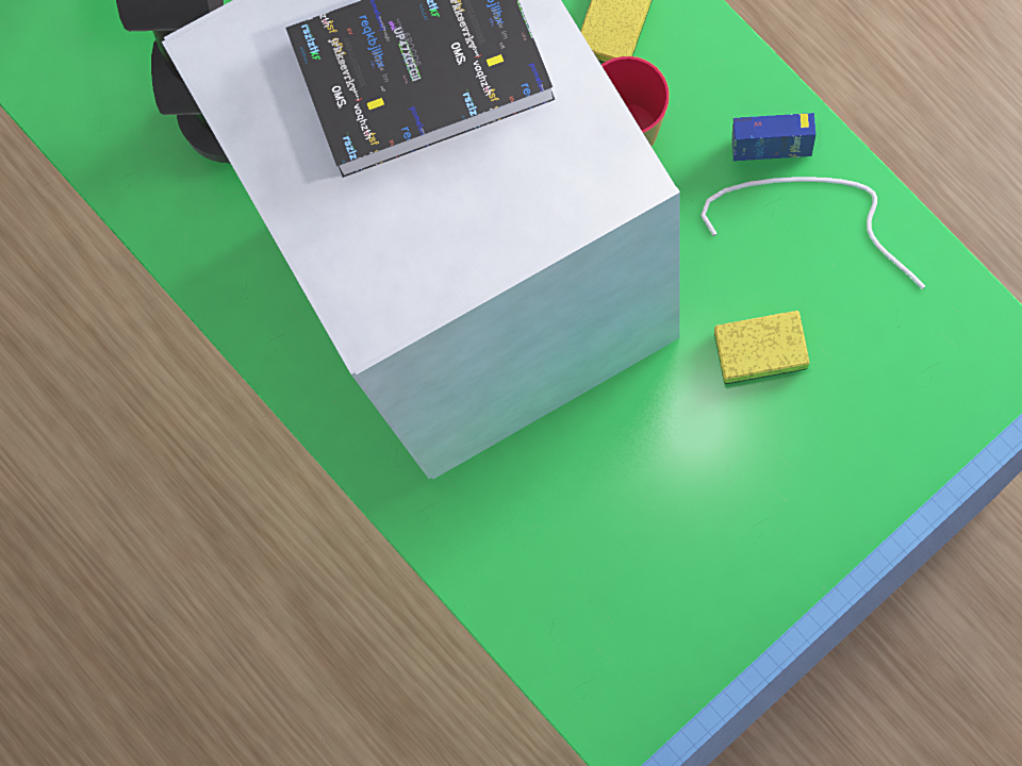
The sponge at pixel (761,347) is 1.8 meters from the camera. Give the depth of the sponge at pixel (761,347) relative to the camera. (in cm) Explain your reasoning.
Depth ≈ 180.0 cm (as stated)
There's nothing to calculate: the depth is 180.0 cm.
